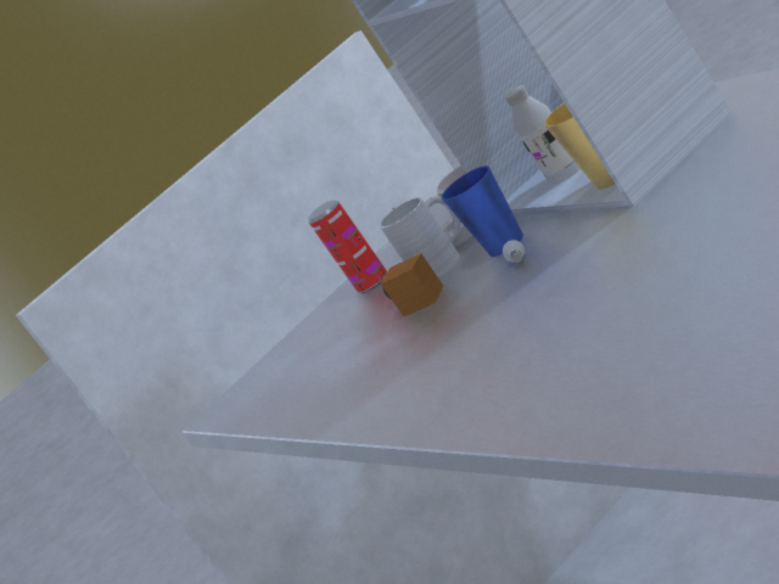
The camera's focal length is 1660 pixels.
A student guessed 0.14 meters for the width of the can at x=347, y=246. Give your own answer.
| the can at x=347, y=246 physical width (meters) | 0.05 |
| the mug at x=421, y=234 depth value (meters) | 2.22 |
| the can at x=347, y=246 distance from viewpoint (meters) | 2.34 |
